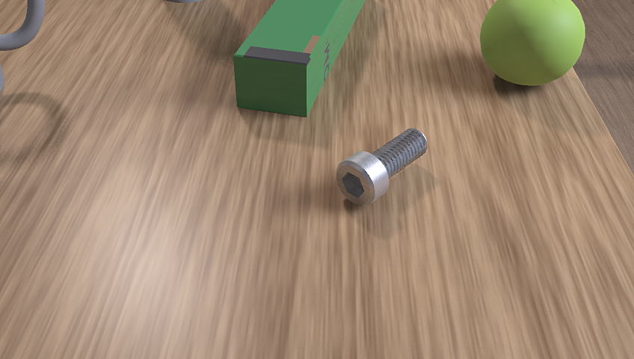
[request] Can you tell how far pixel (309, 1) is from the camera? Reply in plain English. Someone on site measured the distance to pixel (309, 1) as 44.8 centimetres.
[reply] Along the camera's viewing axis, pixel (309, 1) is 44.8 centimetres out.
